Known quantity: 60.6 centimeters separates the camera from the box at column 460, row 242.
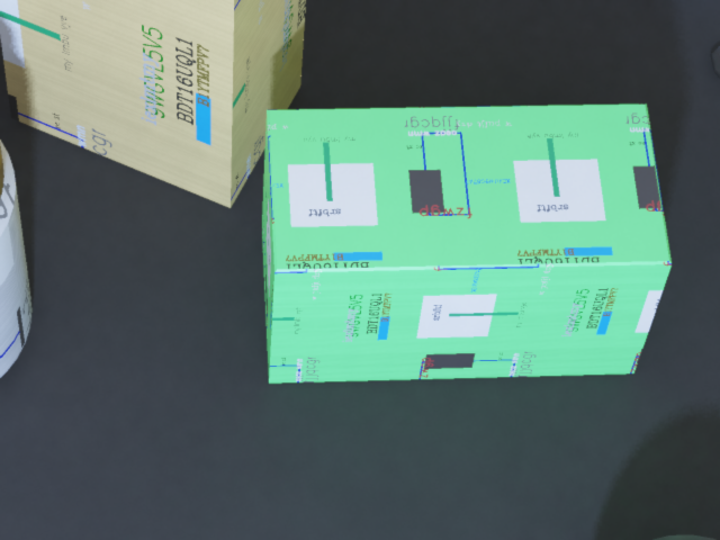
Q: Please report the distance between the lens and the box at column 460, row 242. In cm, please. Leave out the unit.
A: 60.6
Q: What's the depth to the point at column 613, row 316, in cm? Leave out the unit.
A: 63
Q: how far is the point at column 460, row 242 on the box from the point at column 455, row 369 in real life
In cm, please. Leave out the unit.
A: 5.9
